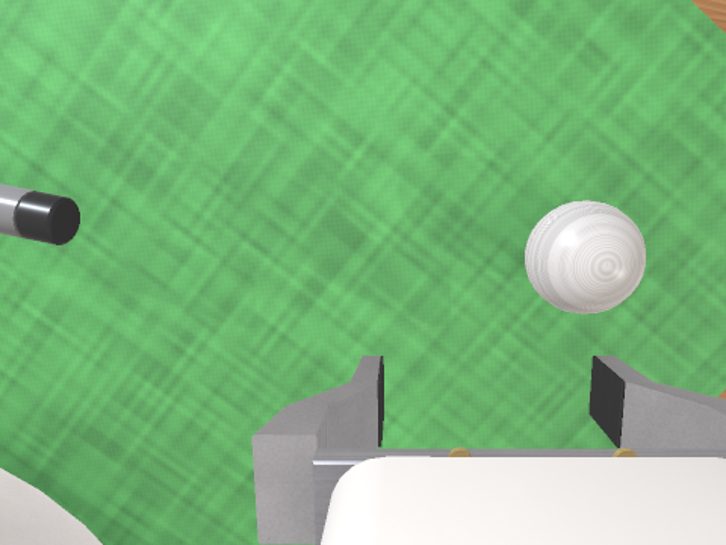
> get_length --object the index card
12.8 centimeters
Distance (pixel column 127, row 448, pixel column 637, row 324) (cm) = 22
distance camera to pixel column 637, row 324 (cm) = 18.8
